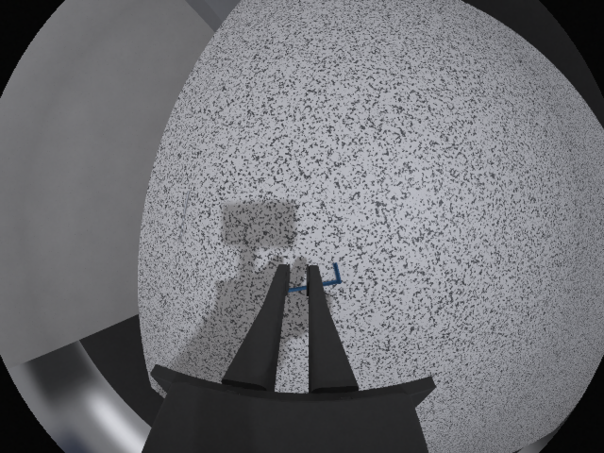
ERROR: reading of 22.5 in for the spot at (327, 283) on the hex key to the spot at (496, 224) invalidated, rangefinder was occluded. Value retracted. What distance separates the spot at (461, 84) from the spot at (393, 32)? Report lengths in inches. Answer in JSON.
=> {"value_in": 3.9}
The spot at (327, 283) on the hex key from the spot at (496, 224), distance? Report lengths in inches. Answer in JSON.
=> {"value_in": 7.2}
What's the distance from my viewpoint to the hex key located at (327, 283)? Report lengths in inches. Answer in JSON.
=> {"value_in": 6.9}
